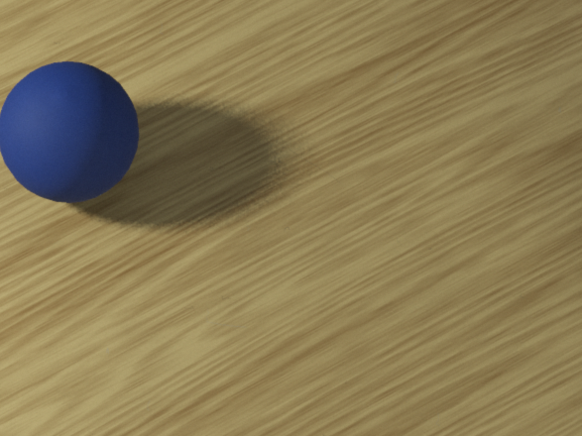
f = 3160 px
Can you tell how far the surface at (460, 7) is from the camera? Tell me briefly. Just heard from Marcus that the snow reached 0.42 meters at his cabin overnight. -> Somewhere near 1.004 meters.
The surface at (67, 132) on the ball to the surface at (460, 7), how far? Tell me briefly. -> About 0.144 meters.
